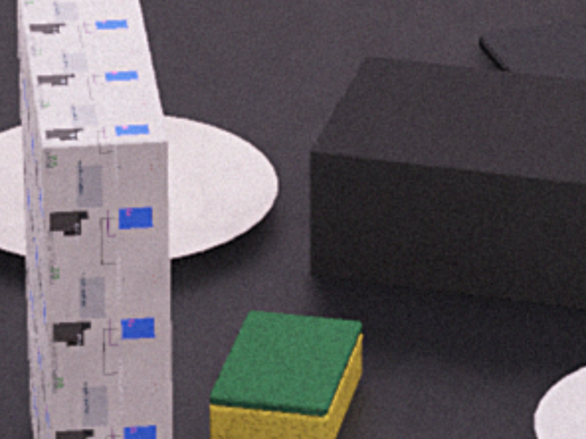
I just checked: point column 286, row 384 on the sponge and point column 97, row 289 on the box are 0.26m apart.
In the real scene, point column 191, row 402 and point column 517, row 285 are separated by 0.23m, point to point.
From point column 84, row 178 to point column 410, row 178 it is 0.45m.
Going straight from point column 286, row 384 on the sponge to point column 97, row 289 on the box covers 0.26m.
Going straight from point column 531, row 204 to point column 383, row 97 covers 0.14m.
